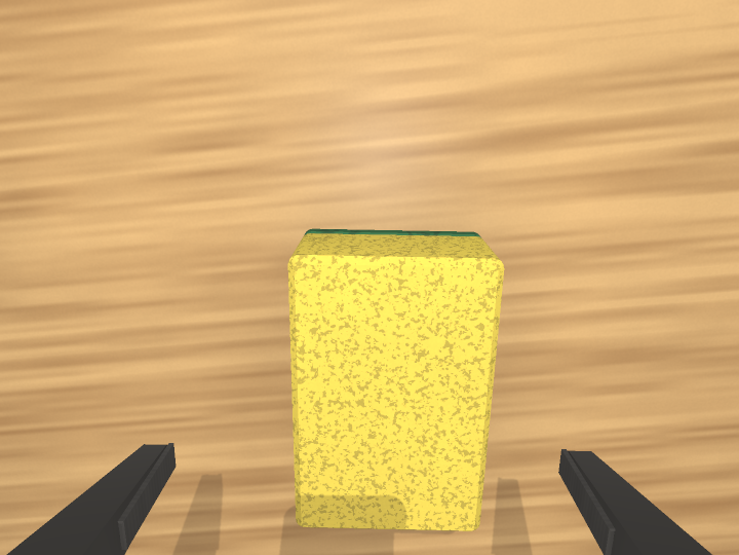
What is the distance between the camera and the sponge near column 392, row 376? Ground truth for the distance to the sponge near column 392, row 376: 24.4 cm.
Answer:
The depth is 24.4 cm.
